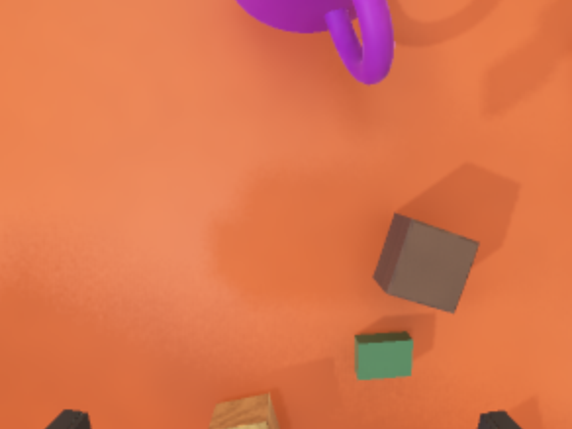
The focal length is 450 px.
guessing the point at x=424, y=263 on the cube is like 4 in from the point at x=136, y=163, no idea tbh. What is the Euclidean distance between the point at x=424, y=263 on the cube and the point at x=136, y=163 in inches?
Approximately 5.3 in.
